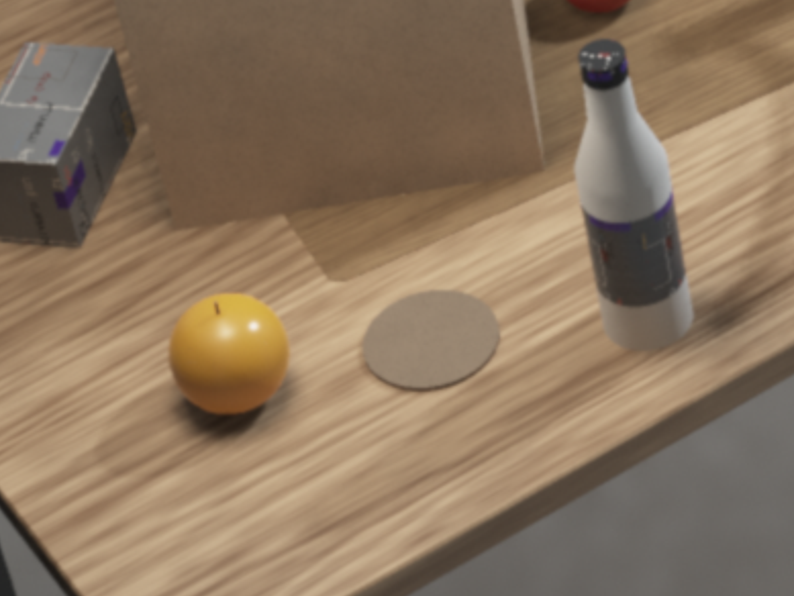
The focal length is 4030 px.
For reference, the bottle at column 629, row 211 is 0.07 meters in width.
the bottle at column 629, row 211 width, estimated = 0.07 meters
